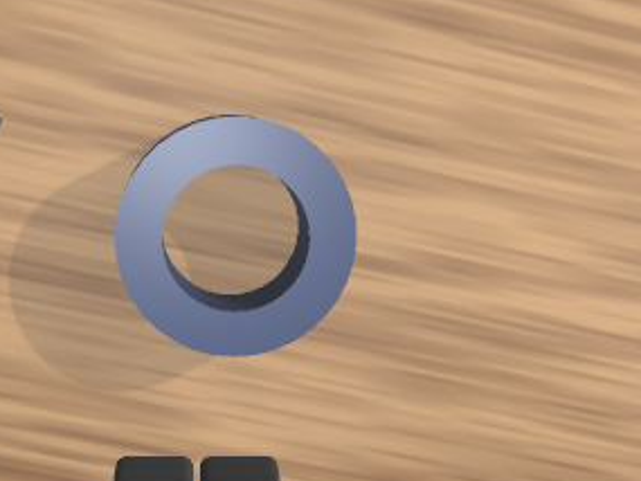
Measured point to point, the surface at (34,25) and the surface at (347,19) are 7 cm apart.
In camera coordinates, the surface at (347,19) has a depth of 22.9 cm.
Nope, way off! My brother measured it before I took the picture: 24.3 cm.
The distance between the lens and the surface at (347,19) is 24.3 cm.
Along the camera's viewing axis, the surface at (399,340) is 25.7 cm out.
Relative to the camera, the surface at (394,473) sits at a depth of 26.2 cm.
